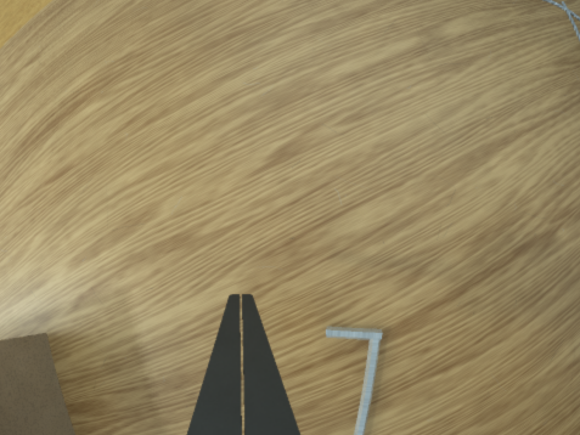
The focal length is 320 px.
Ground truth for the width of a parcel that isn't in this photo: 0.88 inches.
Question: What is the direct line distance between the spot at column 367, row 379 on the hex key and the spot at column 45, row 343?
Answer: That's roughly 9 inches.

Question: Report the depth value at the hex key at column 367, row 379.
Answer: Its depth is about 6 inches.

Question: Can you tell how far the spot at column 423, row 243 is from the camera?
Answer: Looks like 7 inches.

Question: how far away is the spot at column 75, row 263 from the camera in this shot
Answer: 8 inches or so.

